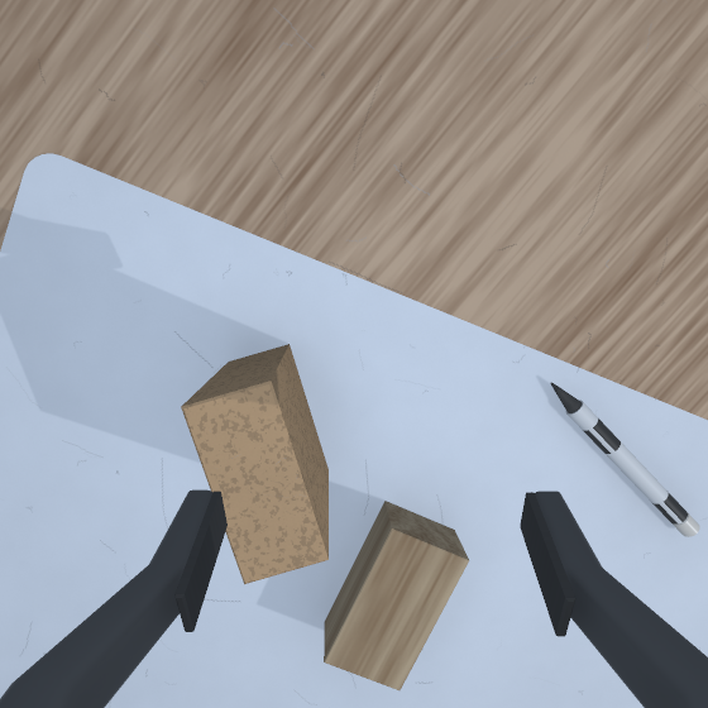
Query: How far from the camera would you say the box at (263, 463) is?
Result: About 6.8 in.
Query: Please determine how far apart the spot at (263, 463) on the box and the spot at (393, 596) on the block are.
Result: About 4.5 in.
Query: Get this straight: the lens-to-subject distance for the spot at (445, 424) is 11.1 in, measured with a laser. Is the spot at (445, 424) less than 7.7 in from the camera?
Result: No.
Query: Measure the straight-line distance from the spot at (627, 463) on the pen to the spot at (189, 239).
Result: About 10.2 in.
